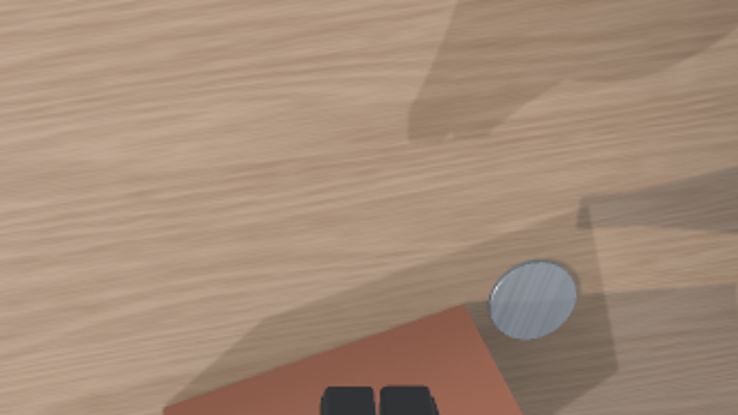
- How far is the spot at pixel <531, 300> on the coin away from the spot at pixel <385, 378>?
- 1.8 inches.
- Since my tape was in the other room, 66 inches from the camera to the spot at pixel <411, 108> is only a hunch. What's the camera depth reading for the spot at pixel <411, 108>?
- 7.9 inches.
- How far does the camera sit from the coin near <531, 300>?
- 8.8 inches.
